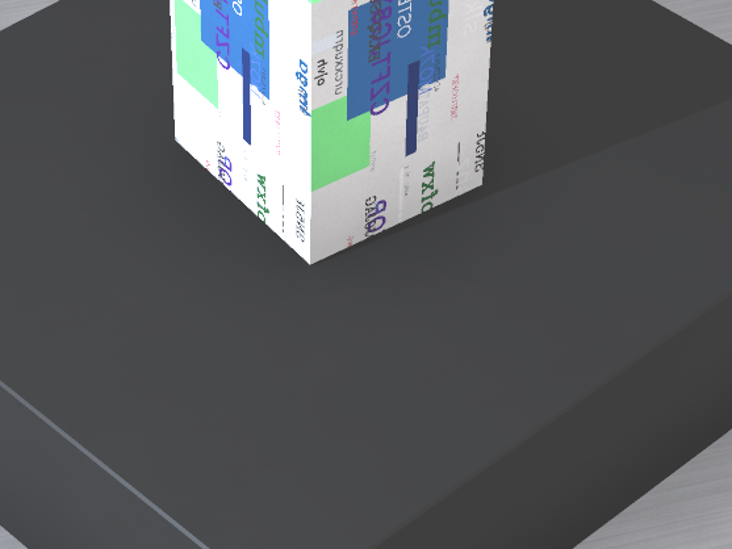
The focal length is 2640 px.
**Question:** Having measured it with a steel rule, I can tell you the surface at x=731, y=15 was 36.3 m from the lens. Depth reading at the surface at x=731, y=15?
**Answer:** 36.3 m can't be right. It looks like about 36.3 in.

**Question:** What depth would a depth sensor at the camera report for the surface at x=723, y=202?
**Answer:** About 29.5 in.

